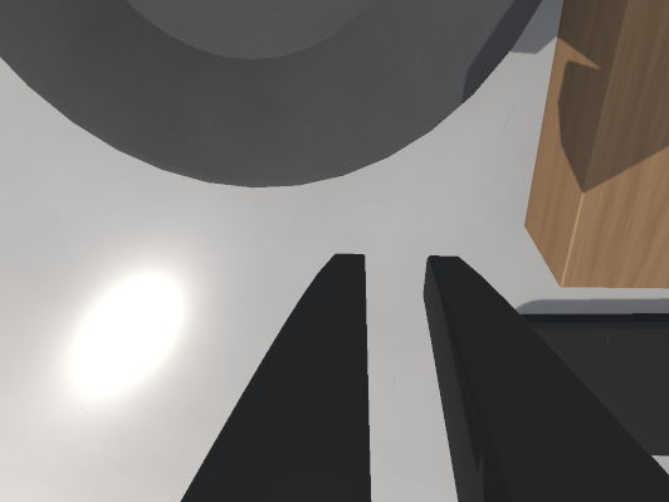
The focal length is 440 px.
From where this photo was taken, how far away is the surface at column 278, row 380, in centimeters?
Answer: 6.8 cm from the camera.
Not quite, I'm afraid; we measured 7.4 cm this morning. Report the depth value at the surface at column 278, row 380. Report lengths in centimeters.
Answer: The camera is 7.4 cm from the surface at column 278, row 380.
